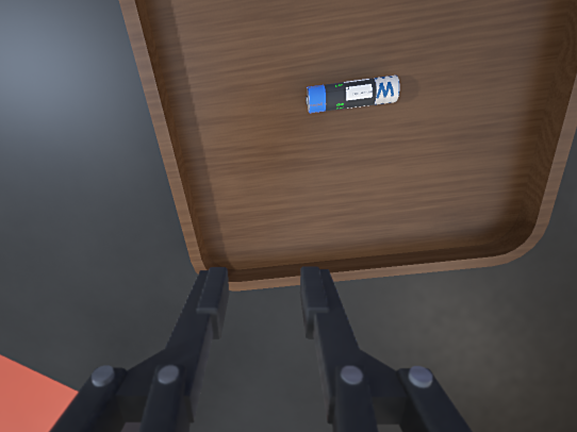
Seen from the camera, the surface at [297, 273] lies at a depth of 9.4 inches.
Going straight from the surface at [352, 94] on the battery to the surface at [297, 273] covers 4.8 inches.
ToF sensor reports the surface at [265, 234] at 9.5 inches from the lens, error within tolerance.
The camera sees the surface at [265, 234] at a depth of 9.5 inches.
